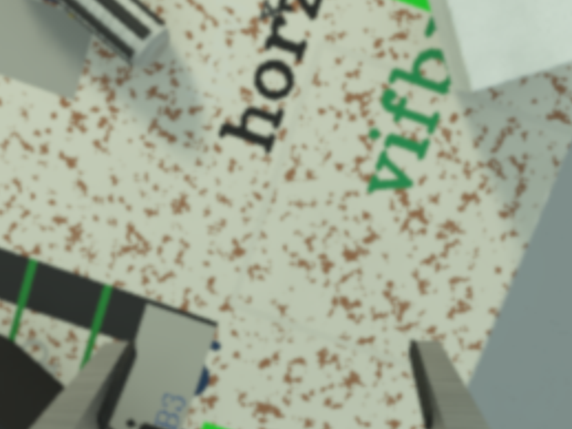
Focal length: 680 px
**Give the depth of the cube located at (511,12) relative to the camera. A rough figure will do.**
It's roughly 9 in from the lens.

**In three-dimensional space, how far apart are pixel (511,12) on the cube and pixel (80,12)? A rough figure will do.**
Looks like 6 in.

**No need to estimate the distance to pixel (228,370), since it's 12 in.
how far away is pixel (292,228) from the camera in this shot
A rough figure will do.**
11 in from the camera.

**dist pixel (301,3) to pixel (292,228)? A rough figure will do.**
I get 4 in.

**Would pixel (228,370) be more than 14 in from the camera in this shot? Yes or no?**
No

